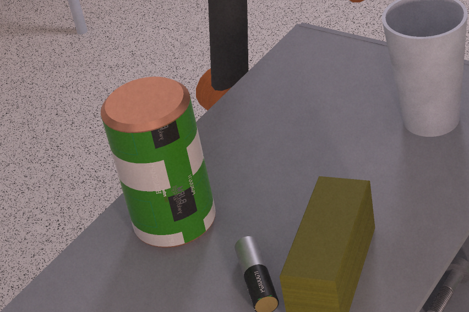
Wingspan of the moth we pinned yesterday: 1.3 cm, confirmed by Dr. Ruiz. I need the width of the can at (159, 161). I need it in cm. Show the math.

Distance ≈ 79.7 cm
Edges: (118, 174), (202, 149)
Apparent size = √((202 - 118)² + (174 - 149)²) = 88 px
Focal length ≈ 1070 px
Physical size = distance · apparent size / focal length = 79.7 · 88 / 1070 = 6.6 cm
